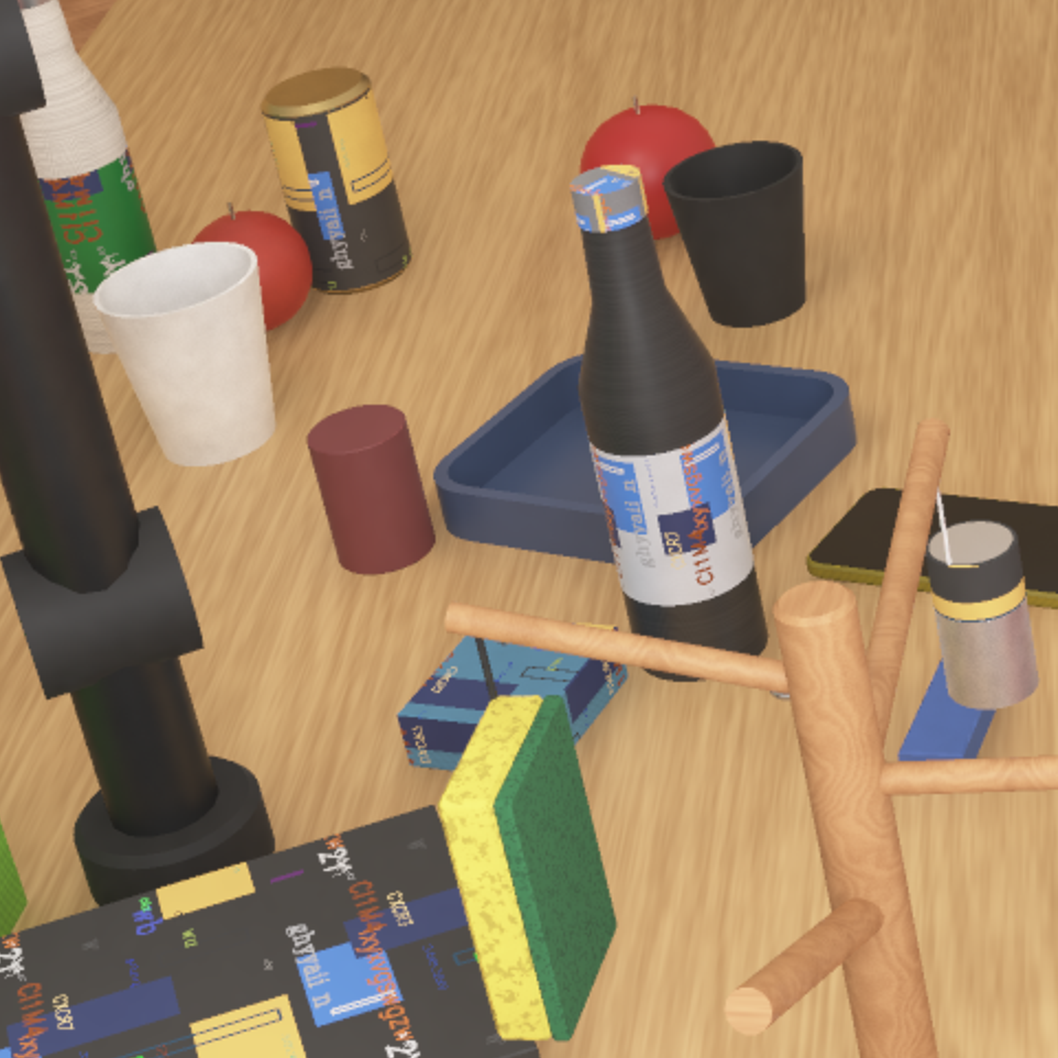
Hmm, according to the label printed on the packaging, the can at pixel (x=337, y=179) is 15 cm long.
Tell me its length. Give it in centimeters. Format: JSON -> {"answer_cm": 15}
